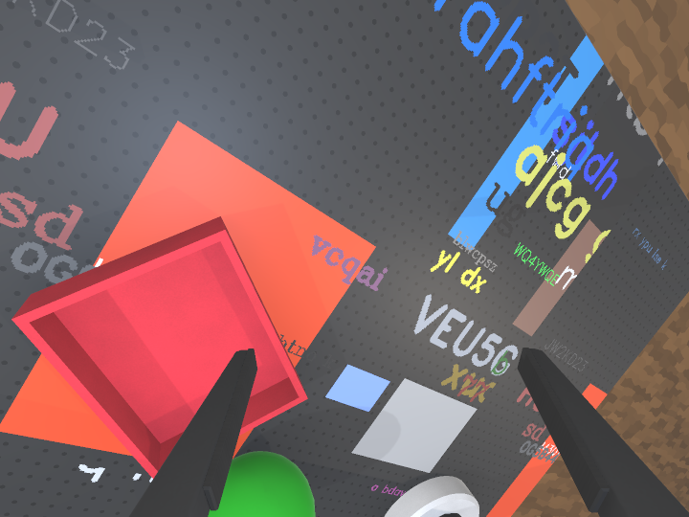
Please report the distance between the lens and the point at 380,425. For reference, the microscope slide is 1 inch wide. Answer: It's about 11 inches away.
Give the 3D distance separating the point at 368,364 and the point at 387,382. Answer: Roughly 0.9 inches in a straight line.
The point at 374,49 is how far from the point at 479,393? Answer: ~10.1 inches
